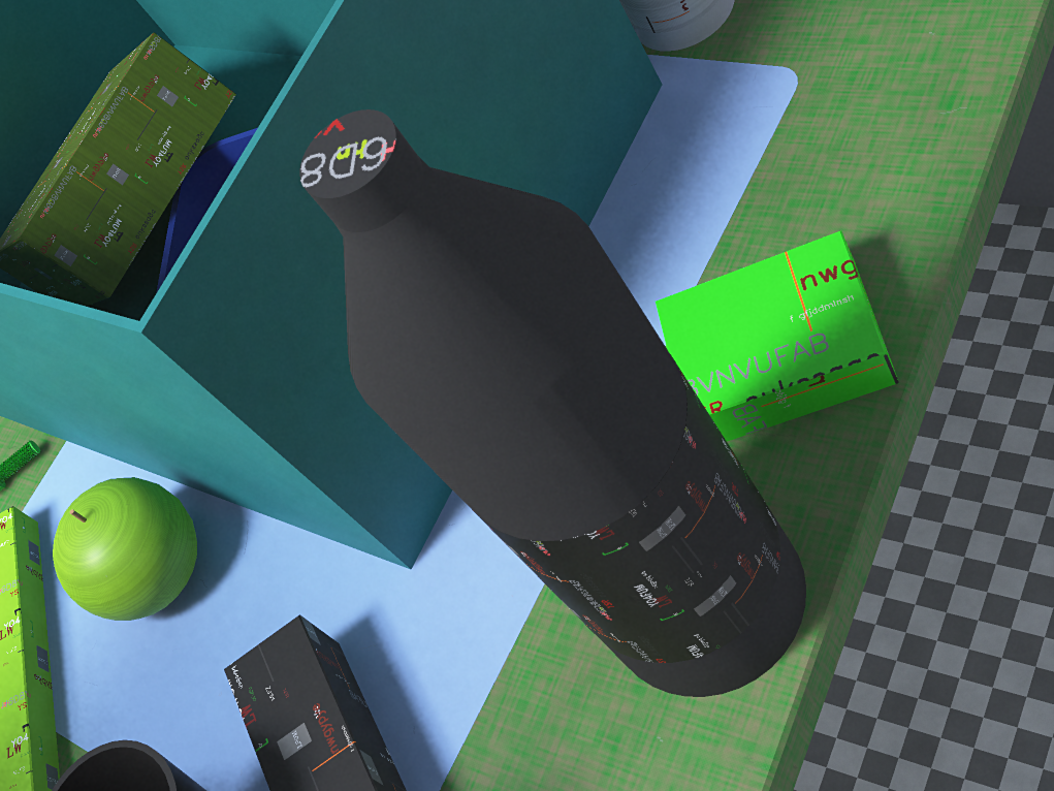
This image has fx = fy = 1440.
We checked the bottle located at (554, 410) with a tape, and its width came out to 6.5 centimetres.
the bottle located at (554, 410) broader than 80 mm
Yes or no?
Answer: no
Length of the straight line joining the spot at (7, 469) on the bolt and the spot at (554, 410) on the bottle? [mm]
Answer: 406 mm
